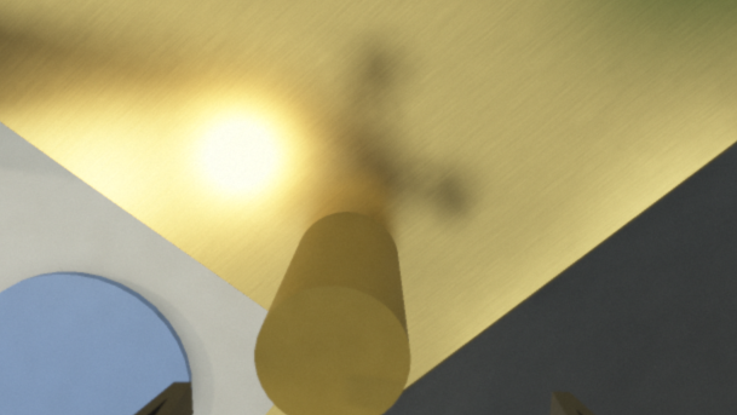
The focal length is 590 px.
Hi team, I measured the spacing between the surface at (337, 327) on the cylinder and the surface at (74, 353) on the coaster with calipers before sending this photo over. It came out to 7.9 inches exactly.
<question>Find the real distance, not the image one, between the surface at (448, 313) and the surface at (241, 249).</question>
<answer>4.7 inches</answer>
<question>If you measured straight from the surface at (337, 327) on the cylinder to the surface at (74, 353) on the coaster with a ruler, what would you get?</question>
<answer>7.9 inches</answer>
